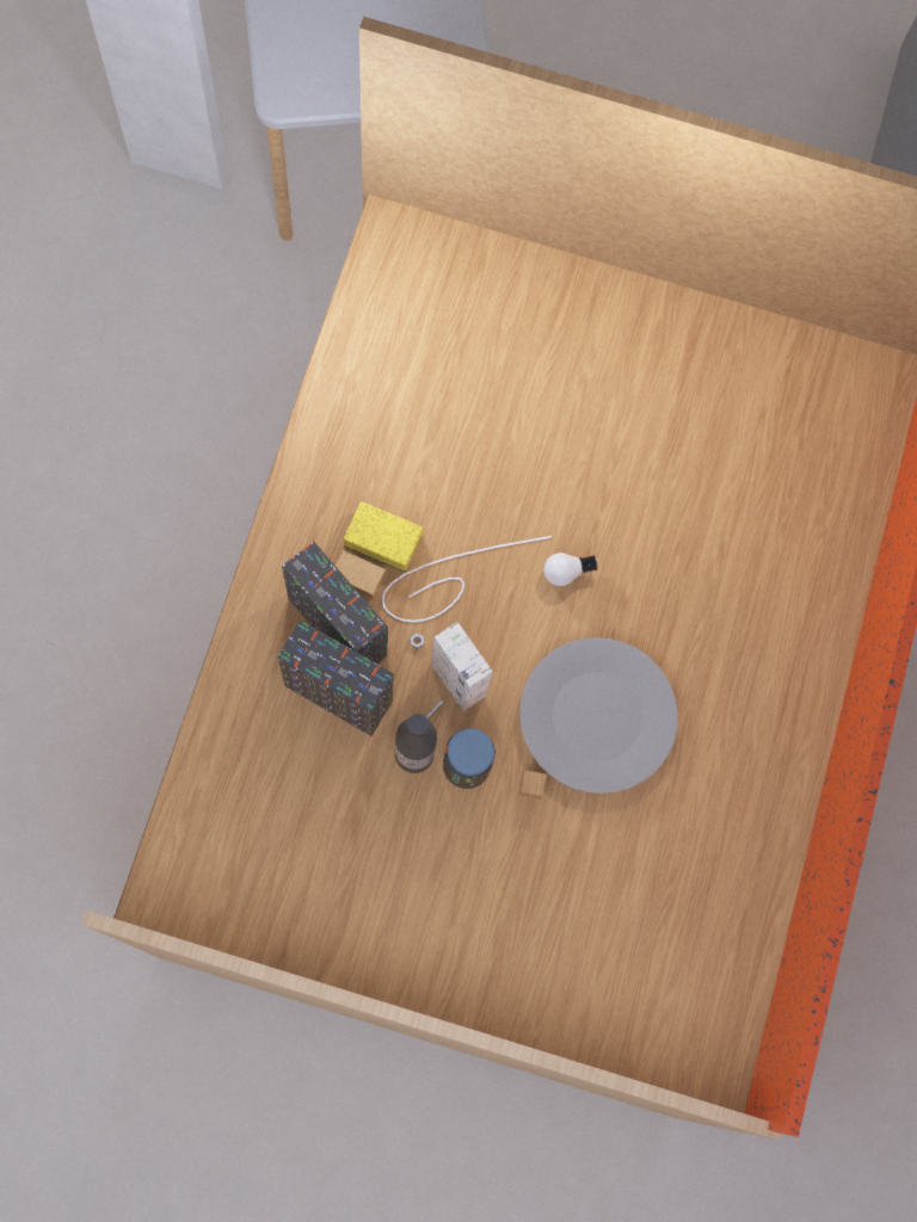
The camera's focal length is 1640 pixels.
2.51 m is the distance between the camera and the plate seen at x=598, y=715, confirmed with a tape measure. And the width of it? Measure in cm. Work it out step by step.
Depth ≈ 251.0 cm (your figure)
Edges: (528, 680), (669, 750)
Size in the image = √((669 - 528)² + (750 - 680)²) = 157 px
Real size = depth · size in the image / focal length = 251.0 · 157 / 1640 = 24.0 cm
